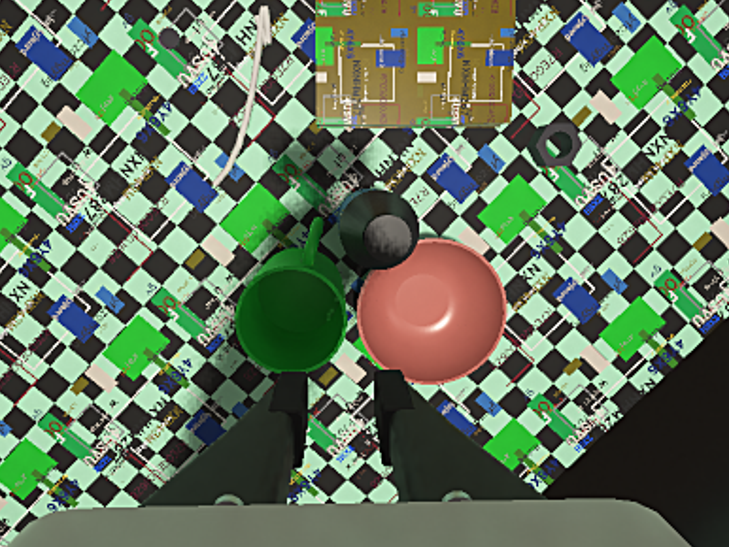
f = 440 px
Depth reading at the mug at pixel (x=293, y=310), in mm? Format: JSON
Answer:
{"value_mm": 439}
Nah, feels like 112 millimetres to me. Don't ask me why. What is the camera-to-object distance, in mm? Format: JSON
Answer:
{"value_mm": 439}
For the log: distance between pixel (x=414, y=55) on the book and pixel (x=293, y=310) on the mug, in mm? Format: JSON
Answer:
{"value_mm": 264}
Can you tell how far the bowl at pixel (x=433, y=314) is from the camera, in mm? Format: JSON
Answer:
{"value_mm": 451}
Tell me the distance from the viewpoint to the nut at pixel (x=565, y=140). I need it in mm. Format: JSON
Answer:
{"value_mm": 419}
